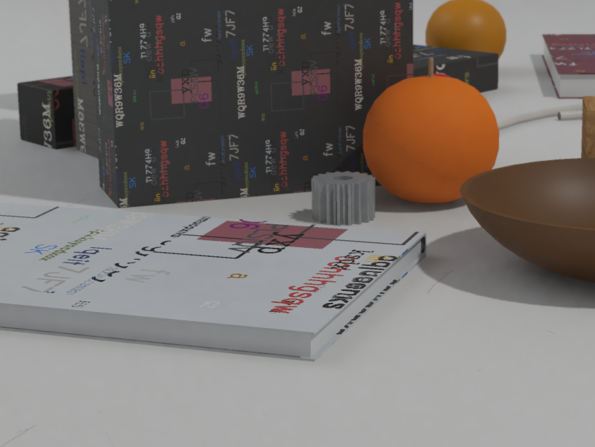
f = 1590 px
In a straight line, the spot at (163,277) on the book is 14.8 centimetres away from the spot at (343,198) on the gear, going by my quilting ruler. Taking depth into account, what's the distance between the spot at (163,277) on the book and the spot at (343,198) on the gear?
14.8 centimetres
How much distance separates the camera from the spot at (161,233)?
approx. 71.2 centimetres
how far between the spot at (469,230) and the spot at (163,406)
approx. 26.3 centimetres
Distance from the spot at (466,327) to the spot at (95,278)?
approx. 15.1 centimetres
